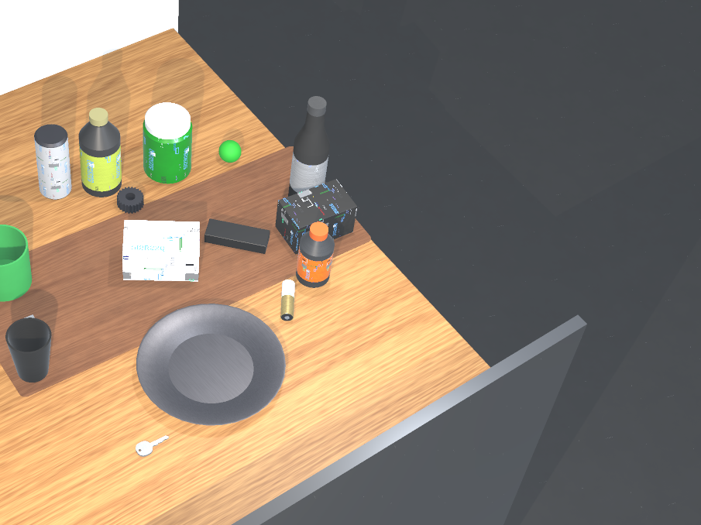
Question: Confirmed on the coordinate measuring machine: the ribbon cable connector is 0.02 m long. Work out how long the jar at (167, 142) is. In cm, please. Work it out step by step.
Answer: Depth: about 230.2 cm
Edges: (167, 102), (167, 183)
Span in pixels = 183 - 102 = 81 px
Focal length: about 1350 px
Actual span = depth * span in pixels / focal length = 230.2 * 81 / 1350 = 13.8 cm
